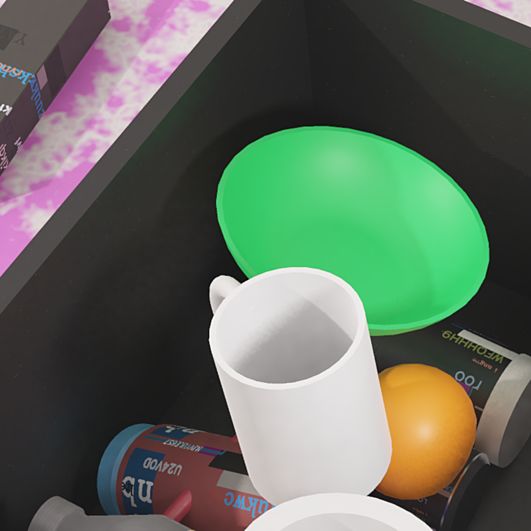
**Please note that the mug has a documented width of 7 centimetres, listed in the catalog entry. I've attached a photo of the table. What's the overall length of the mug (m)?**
0.108 m.

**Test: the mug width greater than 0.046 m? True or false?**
True.

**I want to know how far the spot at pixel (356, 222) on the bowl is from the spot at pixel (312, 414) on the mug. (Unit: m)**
0.196 m.

